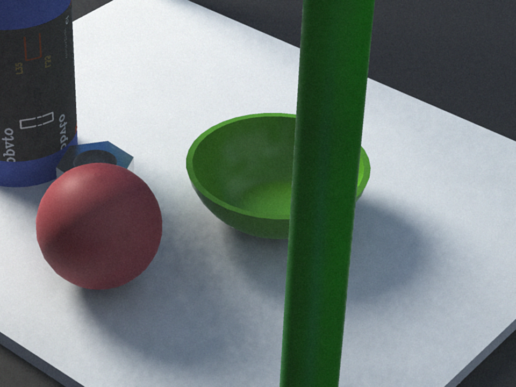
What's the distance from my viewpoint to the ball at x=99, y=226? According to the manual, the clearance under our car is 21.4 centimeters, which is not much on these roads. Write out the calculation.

Actual size: about 5.3 cm
Opposite edges: (36, 226), (162, 226)
Apparent size = 162 - 36 = 126 px
Focal length: about 1470 px
Distance = focal length * actual size / apparent size = 1470 * 5.3 / 126 = 61.8 cm
